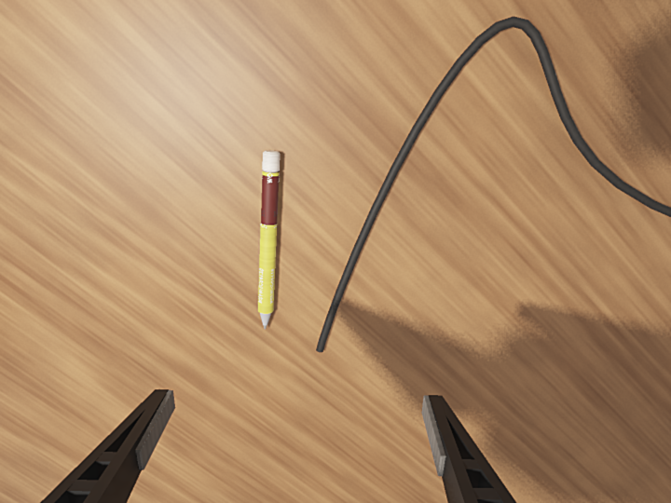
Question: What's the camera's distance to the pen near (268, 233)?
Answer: That's 0.241m.

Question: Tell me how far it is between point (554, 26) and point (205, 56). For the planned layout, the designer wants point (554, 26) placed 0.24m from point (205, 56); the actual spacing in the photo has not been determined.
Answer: I get 0.17m.

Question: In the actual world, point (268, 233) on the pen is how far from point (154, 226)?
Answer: approx 0.066m

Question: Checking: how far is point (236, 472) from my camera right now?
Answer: I'd estimate 0.309m.

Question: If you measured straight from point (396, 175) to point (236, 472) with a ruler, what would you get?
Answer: My estimate is 0.231m.

